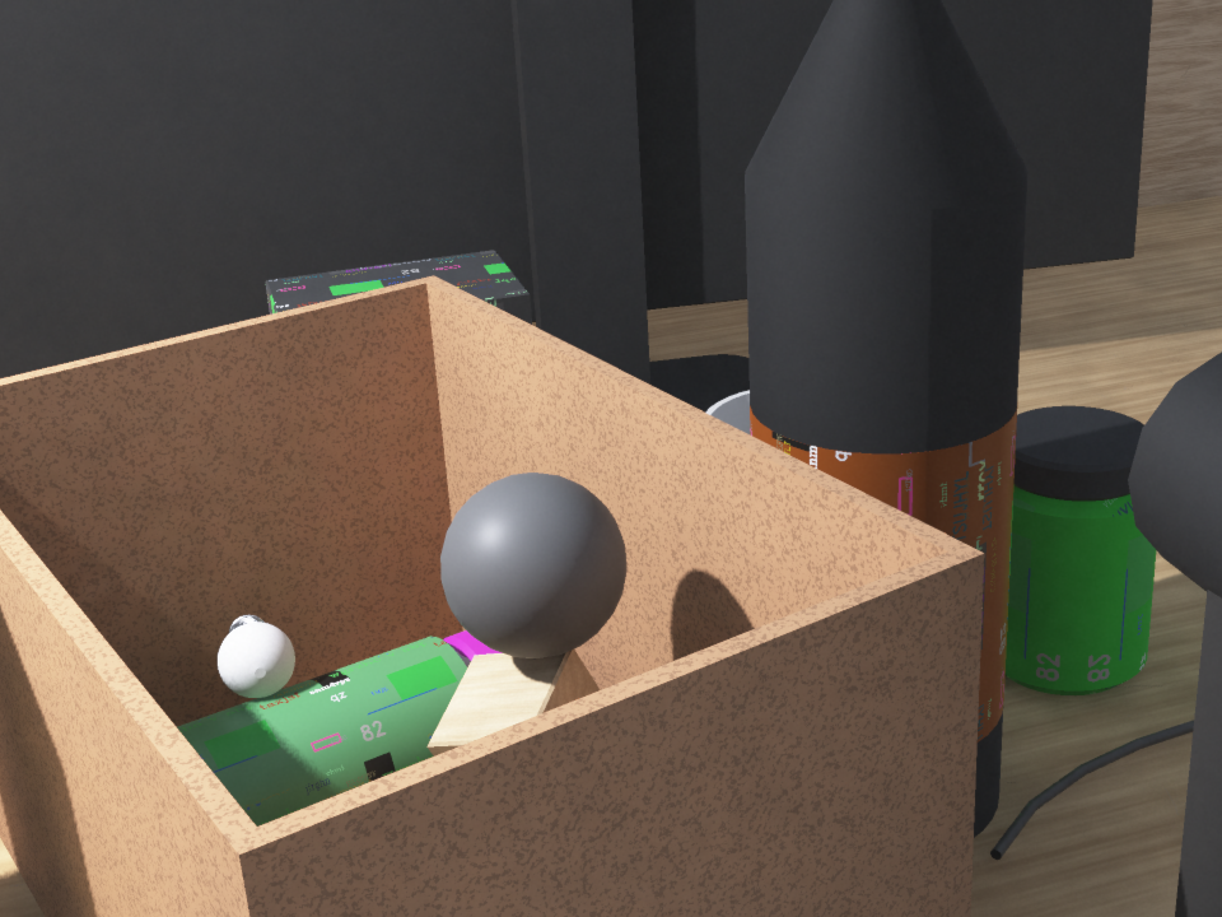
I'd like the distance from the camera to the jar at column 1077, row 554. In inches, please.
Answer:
It's about 25.6 inches away.
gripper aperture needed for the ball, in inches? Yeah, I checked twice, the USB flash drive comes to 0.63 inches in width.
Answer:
I'd put it at 2.1 inches.
